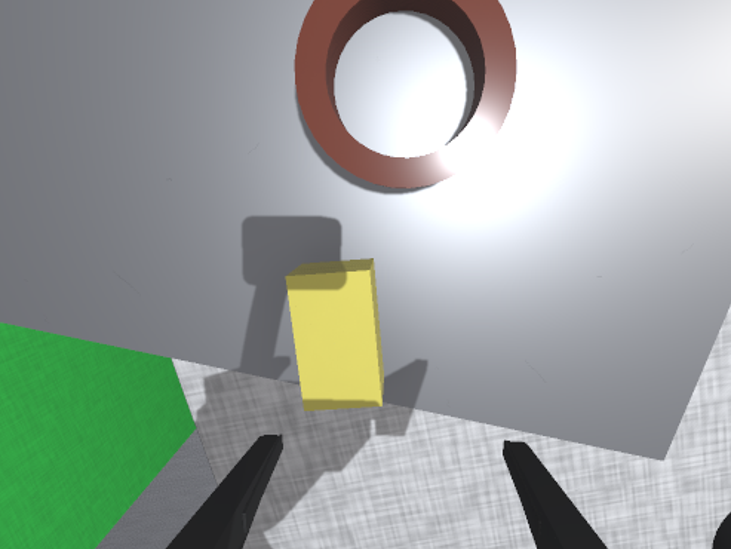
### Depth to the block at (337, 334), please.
187 mm.

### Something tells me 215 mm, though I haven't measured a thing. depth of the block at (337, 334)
187 mm.

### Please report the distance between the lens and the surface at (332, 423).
238 mm.

